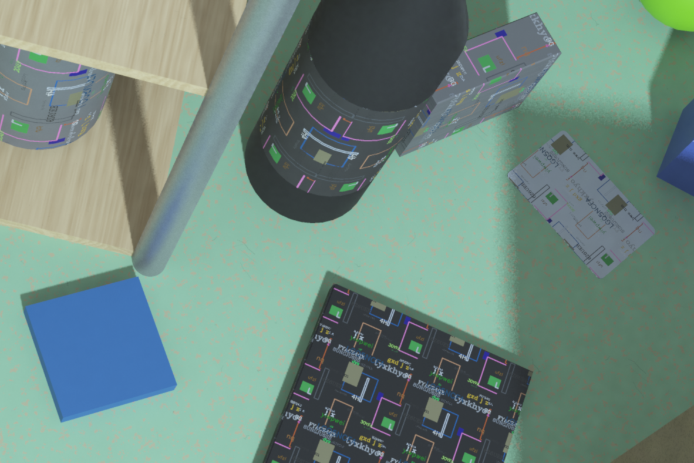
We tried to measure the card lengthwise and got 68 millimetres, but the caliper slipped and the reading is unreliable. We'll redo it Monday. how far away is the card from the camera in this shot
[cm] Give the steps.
Physical size ≈ 8.5 cm
Opposite edges: (535, 152), (628, 255)
Apparent size = sqrt((628 - 535)^2 + (255 - 152)^2) = 139 px
Focal length ≈ 1890 px
Distance = focal length * physical size / apparent size = 1890 * 8.5 / 139 = 115.6 cm
